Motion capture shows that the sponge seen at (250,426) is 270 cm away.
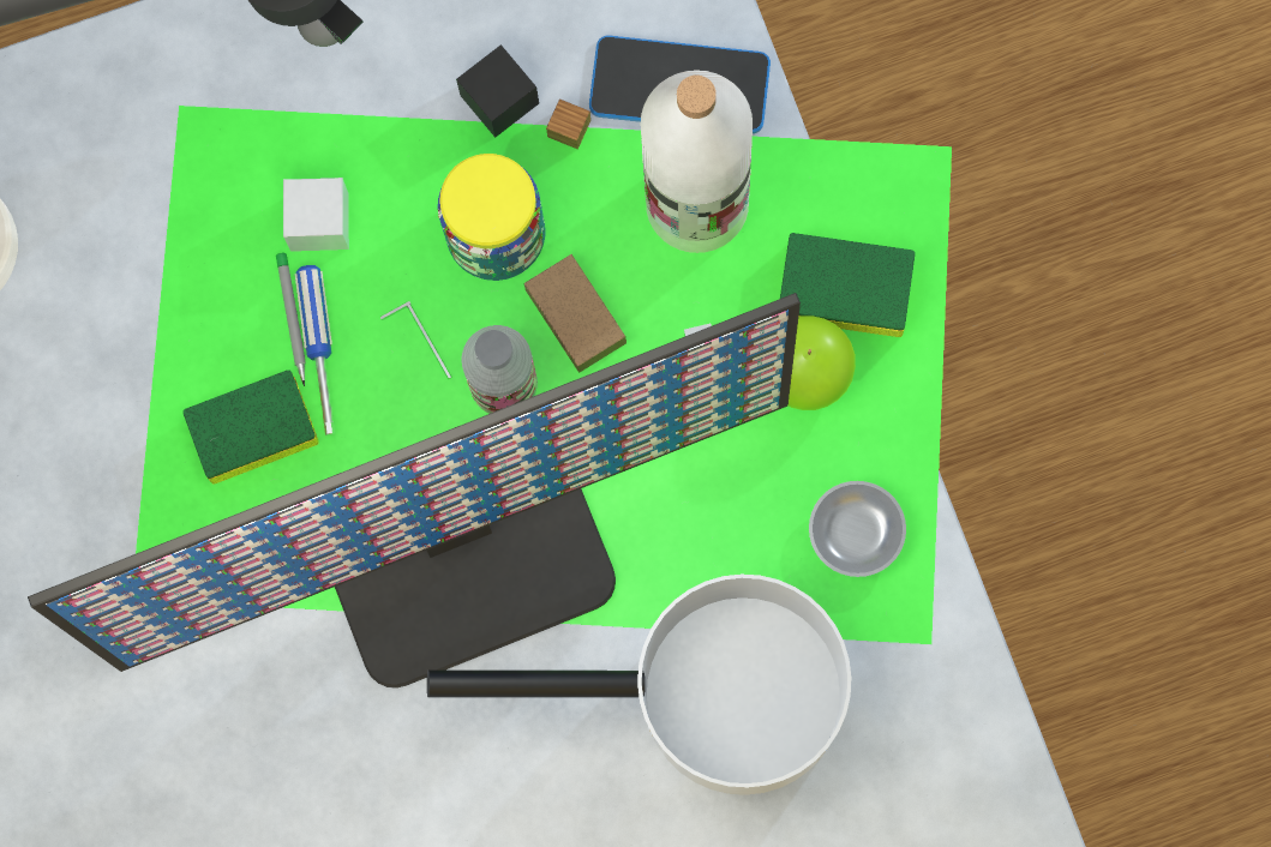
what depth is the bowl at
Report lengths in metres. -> ~2.71 m
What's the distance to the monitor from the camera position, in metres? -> ~2.51 m
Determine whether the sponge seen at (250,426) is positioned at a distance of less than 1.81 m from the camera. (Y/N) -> N
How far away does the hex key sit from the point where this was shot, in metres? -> ~2.75 m
